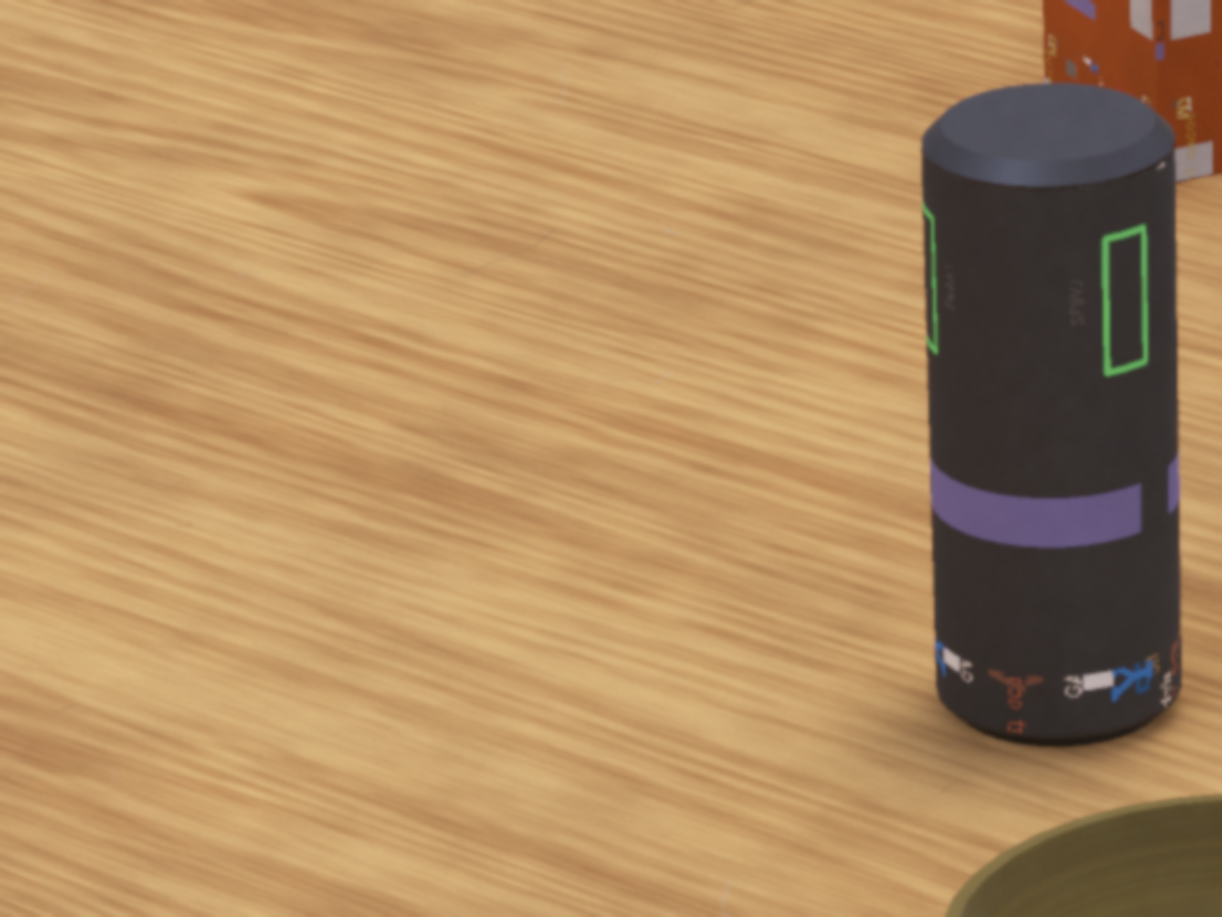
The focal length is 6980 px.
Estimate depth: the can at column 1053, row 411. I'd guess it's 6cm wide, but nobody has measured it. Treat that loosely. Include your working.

Physical size ≈ 5.2 cm
Endpoints: (928, 416), (1176, 412)
Apparent size = √((1176 − 928)² + (416 − 412)²) = 248 px
Distance = focal length × physical size ÷ apparent size = 6980 × 5.2 ÷ 248 = 146.4 cm
